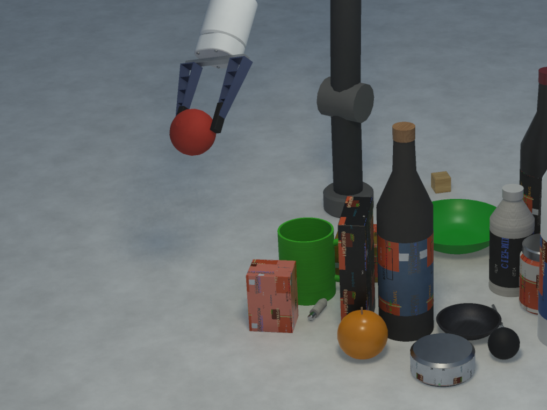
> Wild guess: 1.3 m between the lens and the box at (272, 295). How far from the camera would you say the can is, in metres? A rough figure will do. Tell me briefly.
About 1.9 m.
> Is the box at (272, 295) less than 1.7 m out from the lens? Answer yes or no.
No
